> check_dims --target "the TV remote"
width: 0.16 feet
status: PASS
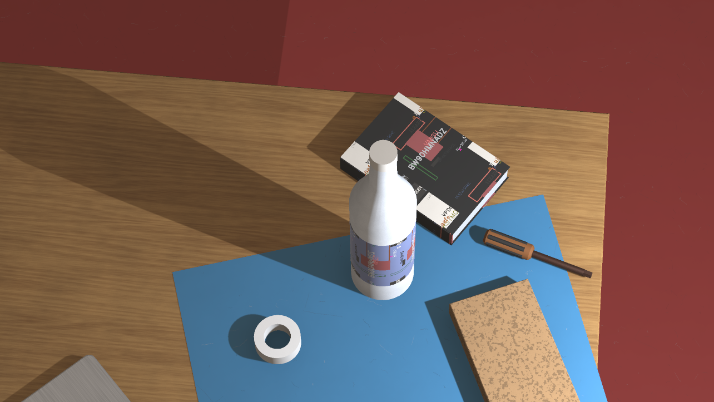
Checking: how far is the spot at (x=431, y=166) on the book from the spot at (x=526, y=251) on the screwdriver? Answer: About 0.5 feet.
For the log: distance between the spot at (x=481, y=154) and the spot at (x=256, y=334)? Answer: About 1.2 feet.
